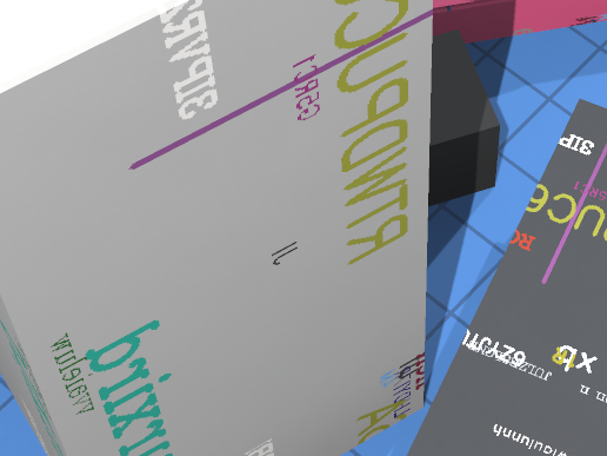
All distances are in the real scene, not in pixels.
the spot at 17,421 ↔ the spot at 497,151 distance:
128 mm
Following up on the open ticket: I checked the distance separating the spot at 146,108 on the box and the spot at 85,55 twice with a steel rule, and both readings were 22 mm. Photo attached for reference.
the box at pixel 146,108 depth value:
298 mm
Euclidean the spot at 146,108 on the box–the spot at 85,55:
22 mm
